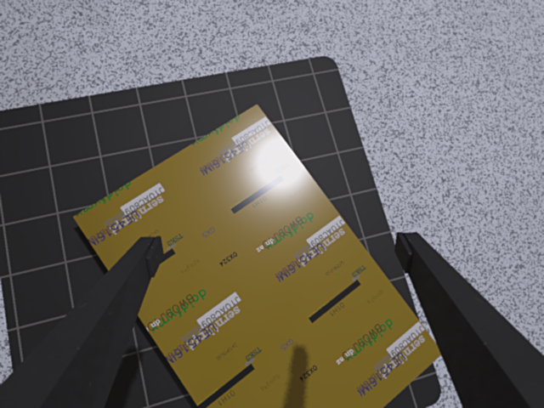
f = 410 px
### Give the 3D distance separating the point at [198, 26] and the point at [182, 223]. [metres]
0.168

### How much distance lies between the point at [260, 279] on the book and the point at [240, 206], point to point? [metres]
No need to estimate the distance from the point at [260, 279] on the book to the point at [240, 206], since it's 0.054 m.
0.054

